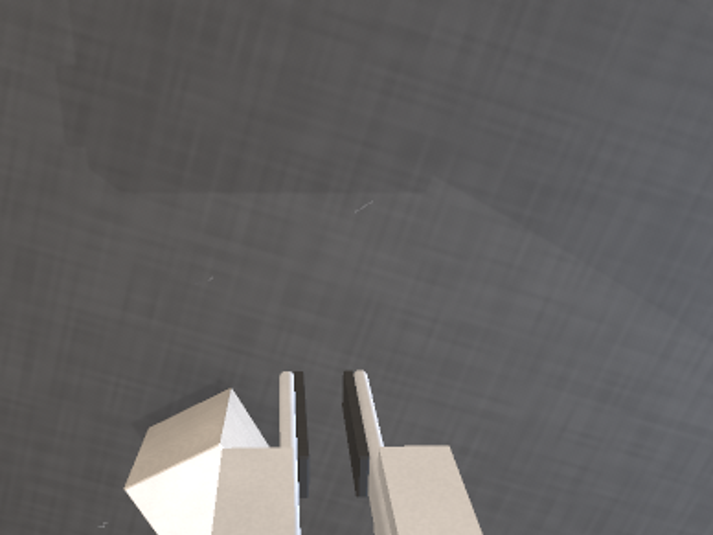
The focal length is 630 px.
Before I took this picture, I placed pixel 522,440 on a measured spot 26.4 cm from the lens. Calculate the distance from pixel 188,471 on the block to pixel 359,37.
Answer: 15.8 cm
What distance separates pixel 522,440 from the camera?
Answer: 26.4 cm
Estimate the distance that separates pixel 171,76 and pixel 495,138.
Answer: 11.4 cm
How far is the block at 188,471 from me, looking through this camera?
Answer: 21.1 cm
